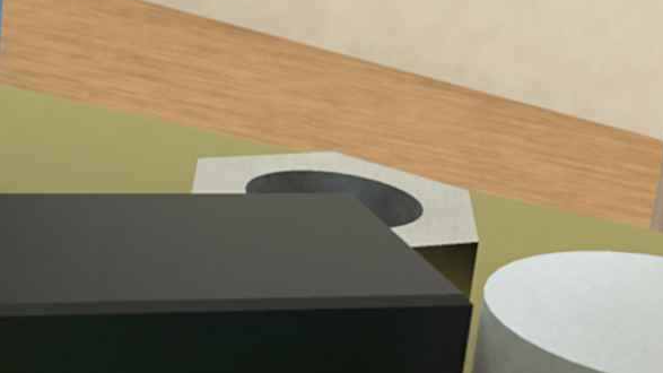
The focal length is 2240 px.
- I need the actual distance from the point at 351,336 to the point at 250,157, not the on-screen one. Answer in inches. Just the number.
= 4.4
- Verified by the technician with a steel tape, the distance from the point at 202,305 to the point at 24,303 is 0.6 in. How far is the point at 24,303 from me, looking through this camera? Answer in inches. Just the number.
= 7.3
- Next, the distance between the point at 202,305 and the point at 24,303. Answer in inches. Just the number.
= 0.6
